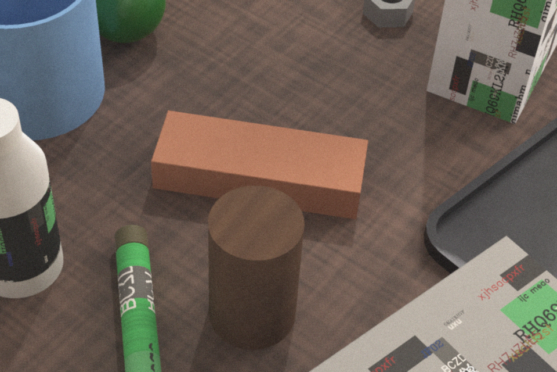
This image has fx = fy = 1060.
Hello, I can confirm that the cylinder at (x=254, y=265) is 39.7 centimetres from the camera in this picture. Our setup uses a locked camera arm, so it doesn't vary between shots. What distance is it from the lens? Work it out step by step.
Depth ≈ 39.7 cm (given)
No estimate is needed, so the answer is 39.7 cm.
